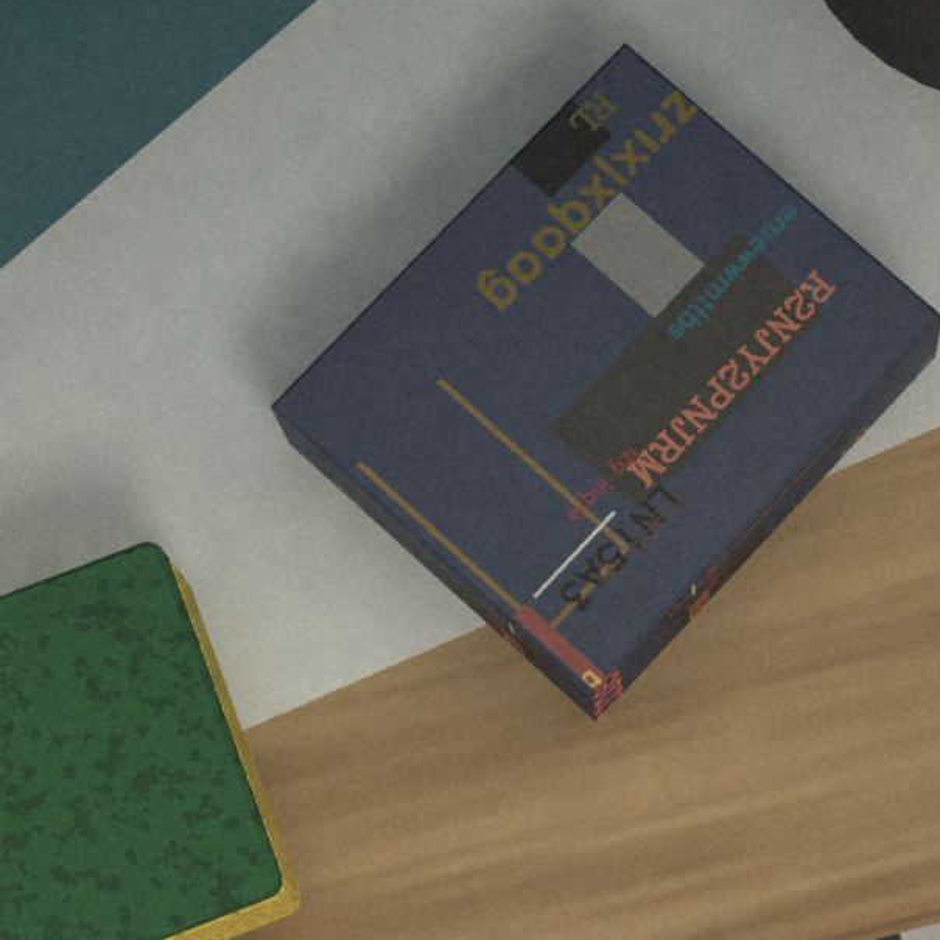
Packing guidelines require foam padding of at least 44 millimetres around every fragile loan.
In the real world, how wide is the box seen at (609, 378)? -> Approximately 86 millimetres.
